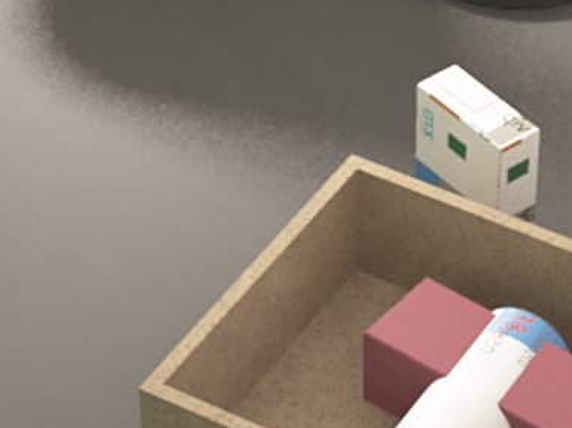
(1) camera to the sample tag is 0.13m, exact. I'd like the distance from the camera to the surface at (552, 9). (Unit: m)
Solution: Relative to the camera, the surface at (552, 9) sits at a depth of 1.74m.
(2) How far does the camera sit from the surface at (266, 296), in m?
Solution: In camera coordinates, the surface at (266, 296) has a depth of 1.48m.
